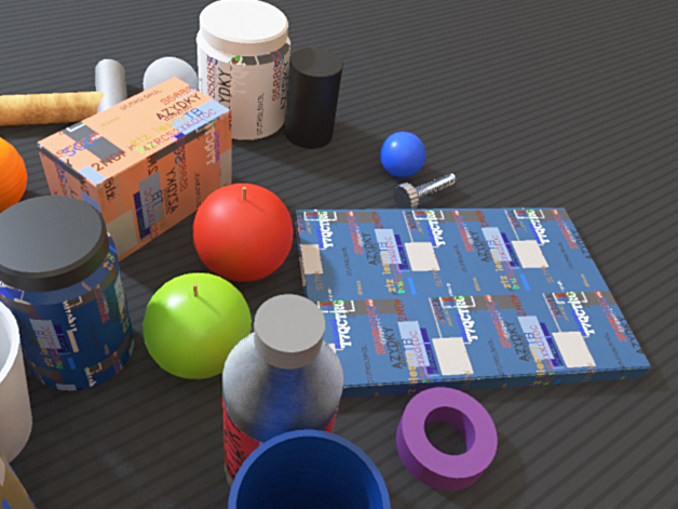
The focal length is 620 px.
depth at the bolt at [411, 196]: 51.2 cm
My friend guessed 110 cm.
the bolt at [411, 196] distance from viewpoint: 51.2 cm
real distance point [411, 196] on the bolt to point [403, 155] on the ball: 4.1 cm
